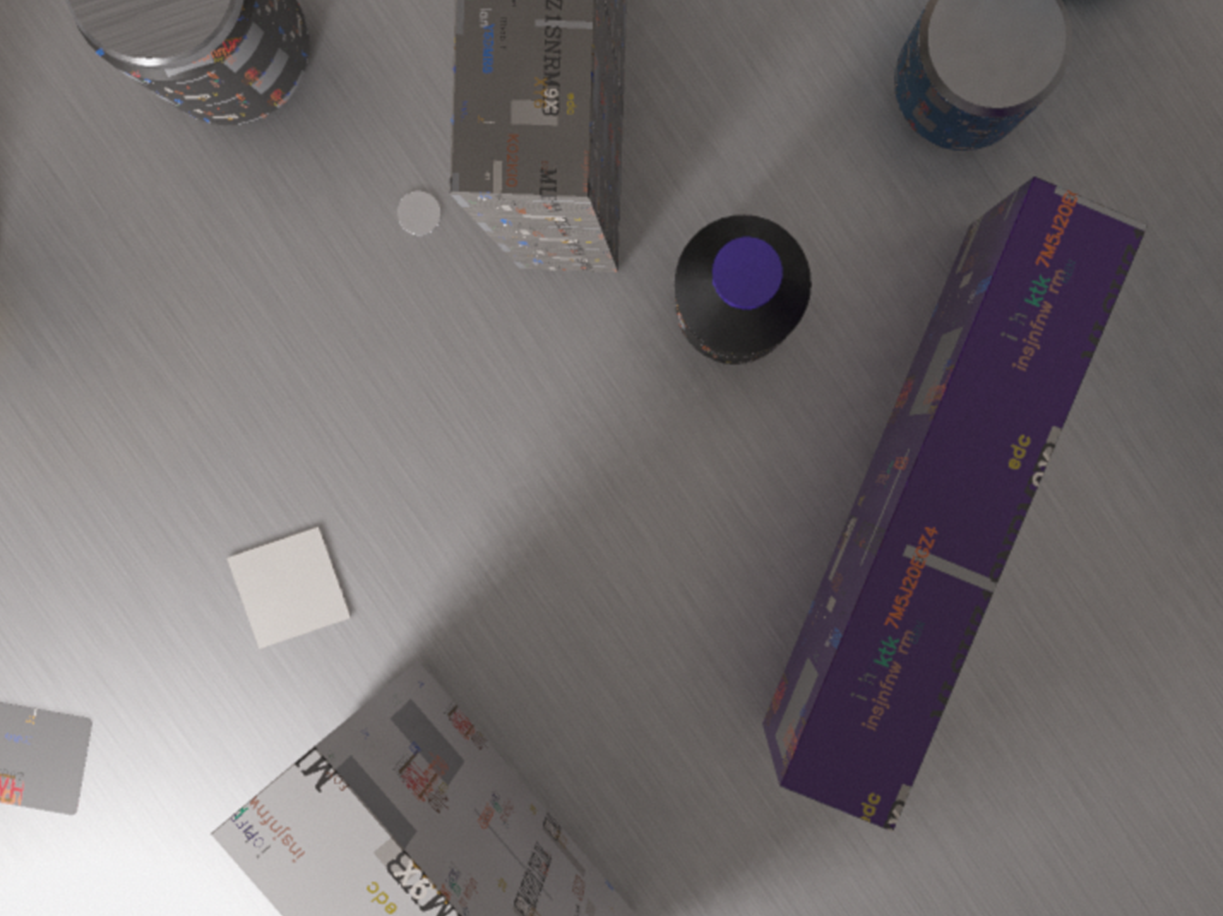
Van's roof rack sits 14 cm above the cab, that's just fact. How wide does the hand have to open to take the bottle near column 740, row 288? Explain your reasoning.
Depth ≈ 84.9 cm
Endpoints: (675, 289), (811, 289)
Apparent size = 811 - 675 = 136 px
Focal length ≈ 1850 px
Actual size = depth * apparent size / focal length = 84.9 * 136 / 1850 = 6.2 cm
